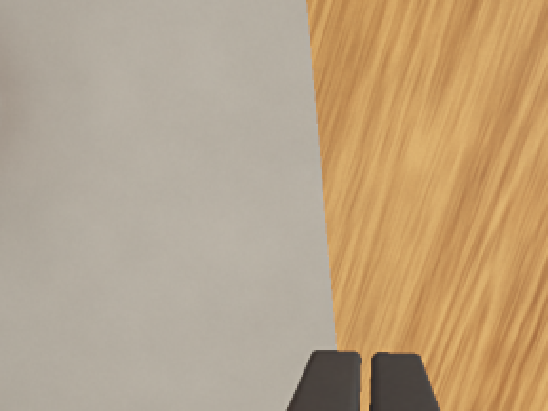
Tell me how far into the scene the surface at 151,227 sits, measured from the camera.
0.368 metres
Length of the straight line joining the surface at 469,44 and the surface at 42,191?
0.145 metres
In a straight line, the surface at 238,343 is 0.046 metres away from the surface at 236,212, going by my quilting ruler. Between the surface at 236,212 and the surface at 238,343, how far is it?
0.046 metres
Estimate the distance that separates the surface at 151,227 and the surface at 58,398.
0.07 metres
